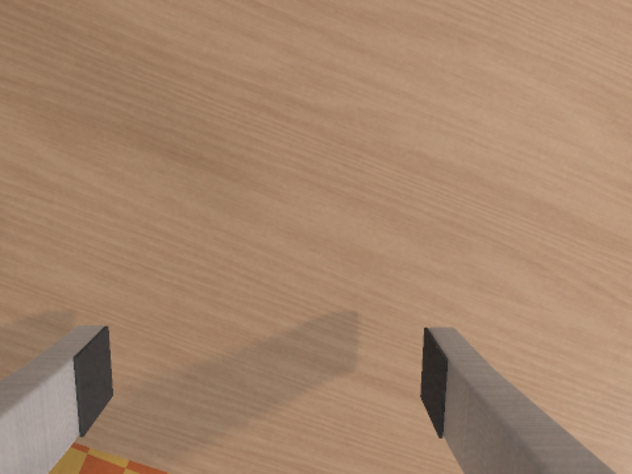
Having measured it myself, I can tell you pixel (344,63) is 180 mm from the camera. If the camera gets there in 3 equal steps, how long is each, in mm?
60
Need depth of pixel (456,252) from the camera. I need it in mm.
194
